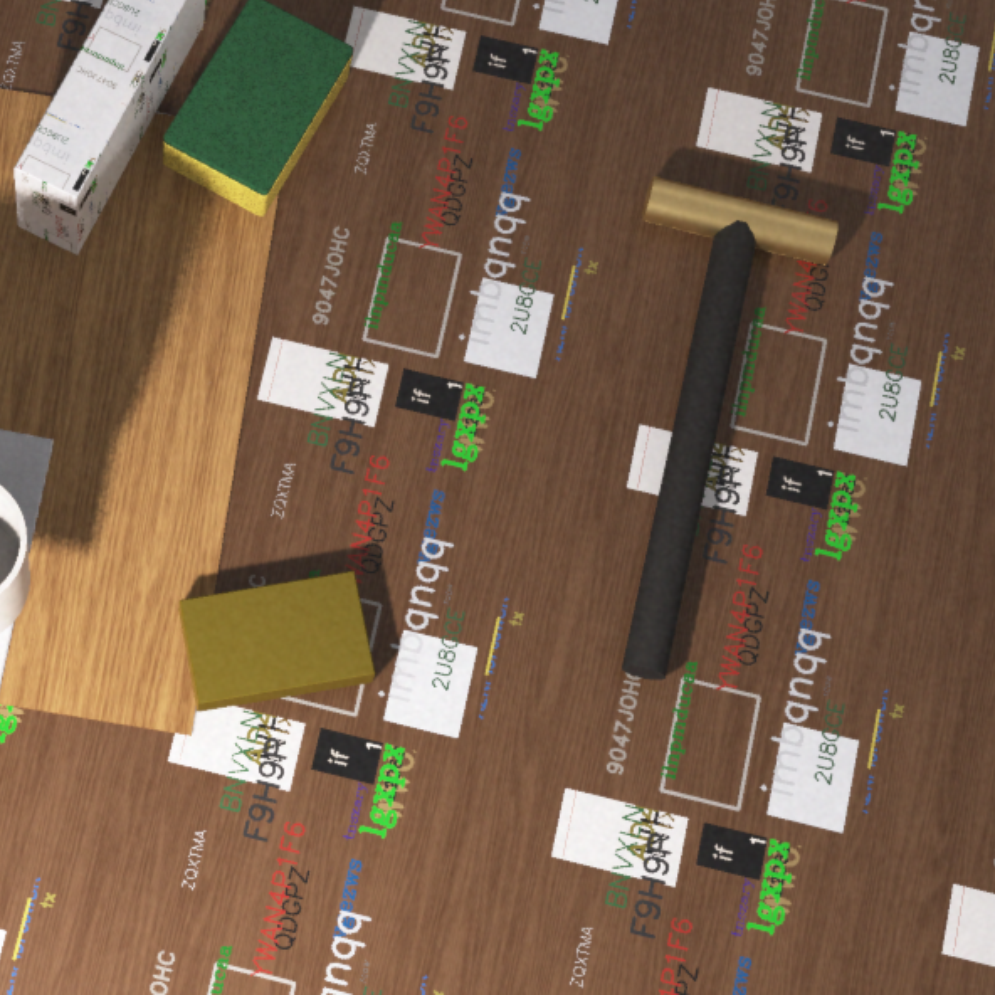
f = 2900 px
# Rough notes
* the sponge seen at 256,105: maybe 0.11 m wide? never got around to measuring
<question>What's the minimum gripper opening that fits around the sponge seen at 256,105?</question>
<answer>Width-wise, the sponge seen at 256,105 comes in at 0.07 m.</answer>
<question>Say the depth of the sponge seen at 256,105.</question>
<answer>Measured from the camera, the sponge seen at 256,105 is 1.7 m away.</answer>
